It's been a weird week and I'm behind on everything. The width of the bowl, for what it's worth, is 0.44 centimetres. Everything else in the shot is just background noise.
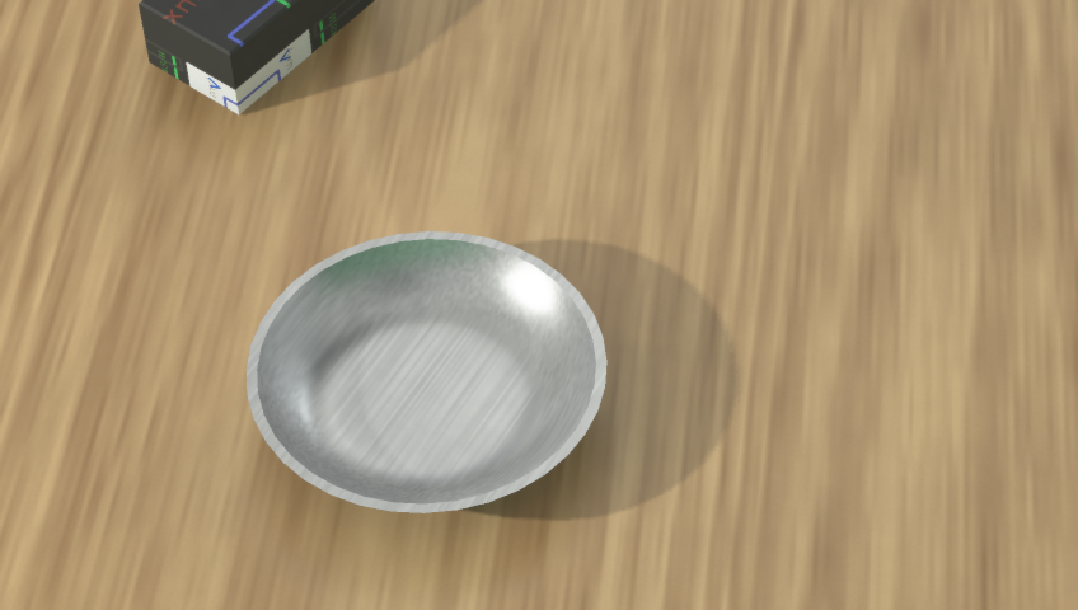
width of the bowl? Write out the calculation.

0.44 centimetres can't be right, so I'll go by the picture.
Depth ~ 68.6 cm
Edges: (247, 372), (605, 372)
Size in pixels = 605 - 247 = 358 px
Focal length ~ 2470 px
True size = depth * size in pixels / focal length = 68.6 * 358 / 2470 = 9.9 cm
